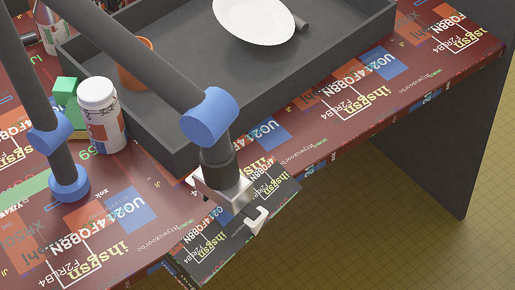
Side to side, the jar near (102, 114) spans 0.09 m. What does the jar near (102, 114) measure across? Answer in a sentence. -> The span of the jar near (102, 114) from edge to edge is 0.09 m.
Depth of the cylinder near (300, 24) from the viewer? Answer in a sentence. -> The cylinder near (300, 24) sits 2.13 m from the camera.
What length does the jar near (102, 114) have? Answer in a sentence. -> The longest visible dimension of the jar near (102, 114) is 0.2 m.
